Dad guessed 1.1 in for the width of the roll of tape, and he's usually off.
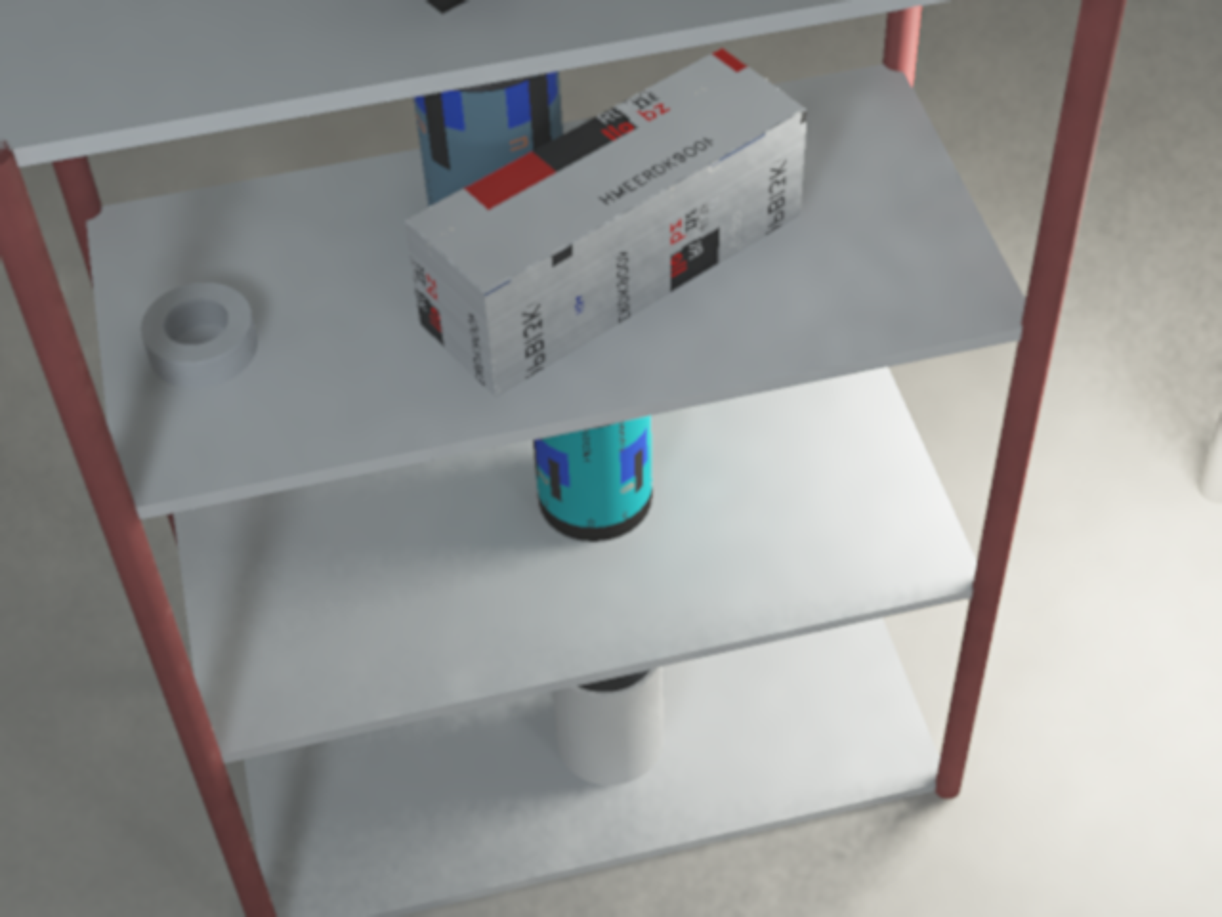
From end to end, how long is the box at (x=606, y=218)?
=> The span of the box at (x=606, y=218) along its longest direction is 8.5 in.
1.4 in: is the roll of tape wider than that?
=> Yes.
